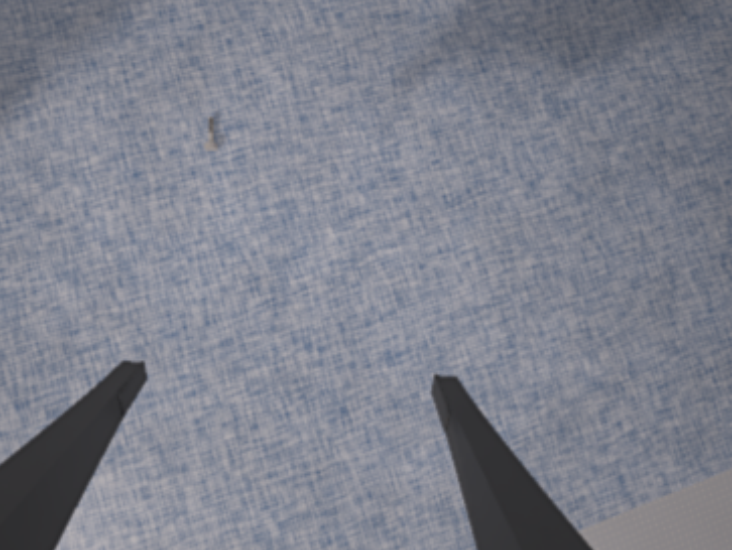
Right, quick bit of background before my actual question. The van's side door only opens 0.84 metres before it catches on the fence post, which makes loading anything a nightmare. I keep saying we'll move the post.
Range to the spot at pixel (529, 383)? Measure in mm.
approx. 328 mm
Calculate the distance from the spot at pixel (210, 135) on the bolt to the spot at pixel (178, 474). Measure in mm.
approx. 249 mm
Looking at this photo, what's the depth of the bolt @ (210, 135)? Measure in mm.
approx. 274 mm
